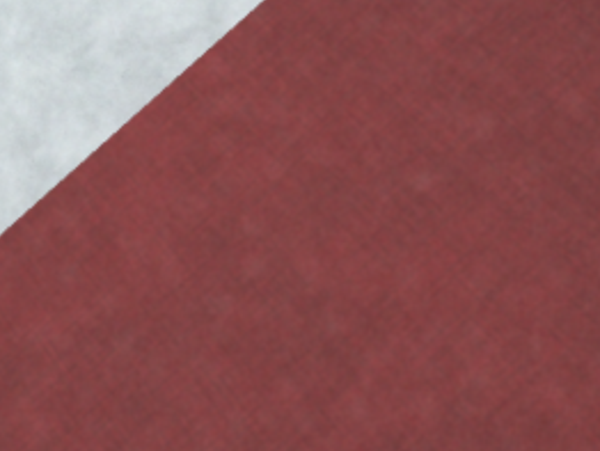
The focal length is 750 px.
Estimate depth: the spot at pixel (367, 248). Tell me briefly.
I'd say 16 centimeters.

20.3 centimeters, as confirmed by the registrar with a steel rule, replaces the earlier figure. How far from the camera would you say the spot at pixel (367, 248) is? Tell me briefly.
I'll go with the given 20.3 centimeters.

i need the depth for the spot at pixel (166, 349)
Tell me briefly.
That's 20.5 centimeters.

